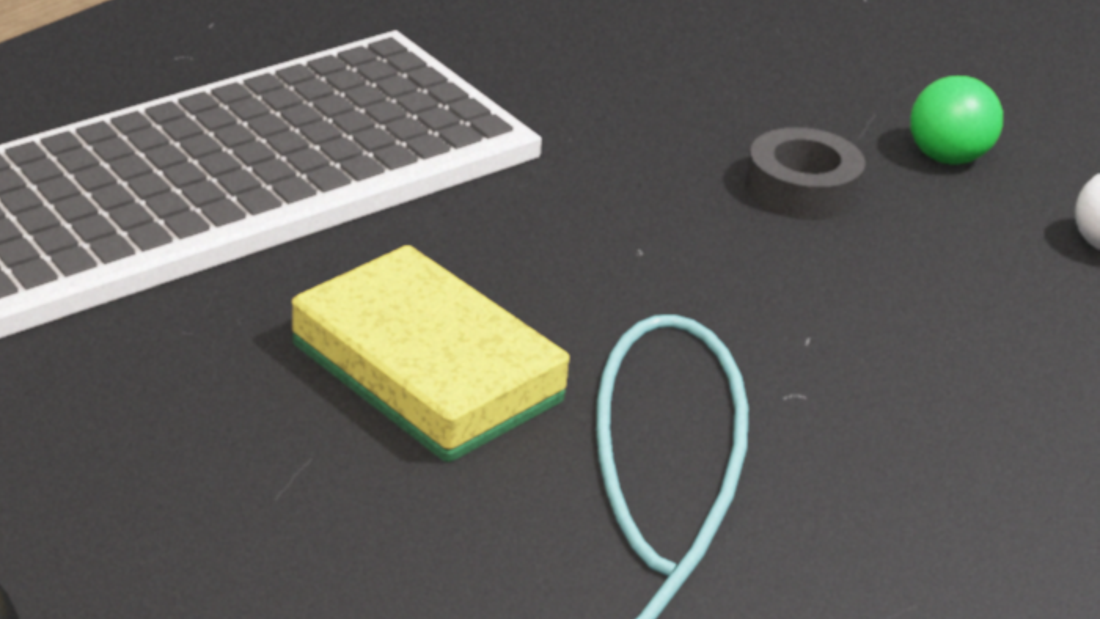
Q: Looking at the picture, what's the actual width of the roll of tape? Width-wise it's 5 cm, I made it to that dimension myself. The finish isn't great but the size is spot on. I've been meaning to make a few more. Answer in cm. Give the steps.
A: Real span ≈ 5.0 cm (your figure)
Answer: 5.0 cm
